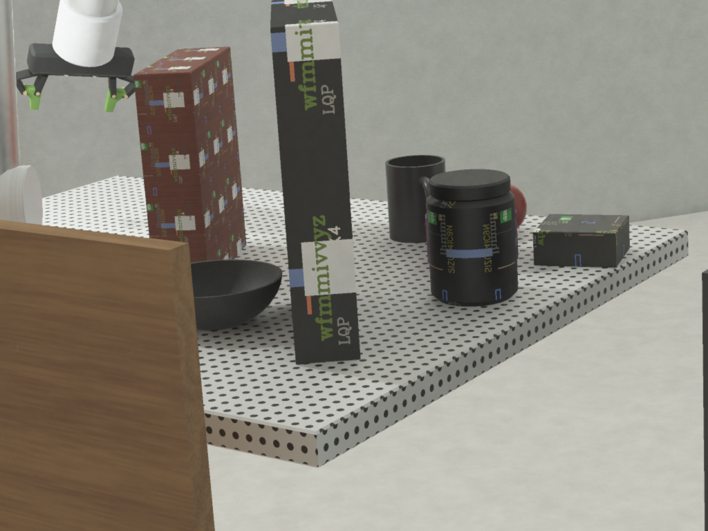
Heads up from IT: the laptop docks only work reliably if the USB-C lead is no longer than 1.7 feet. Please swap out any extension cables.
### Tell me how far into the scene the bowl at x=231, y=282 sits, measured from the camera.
5.4 feet.

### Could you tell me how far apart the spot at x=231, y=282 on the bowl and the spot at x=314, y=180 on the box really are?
0.8 feet.

